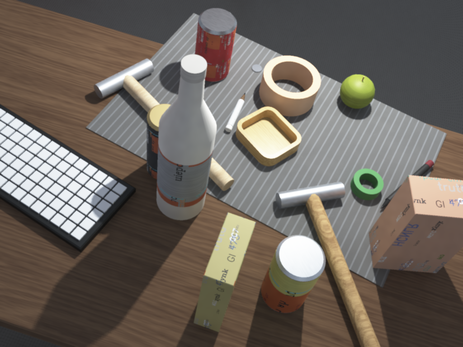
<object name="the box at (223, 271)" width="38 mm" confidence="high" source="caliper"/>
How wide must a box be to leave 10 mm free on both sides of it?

That comes to 58 mm.

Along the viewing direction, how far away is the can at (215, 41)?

963 mm.

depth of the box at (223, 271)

666 mm from the camera.

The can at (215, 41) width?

65 mm wide.

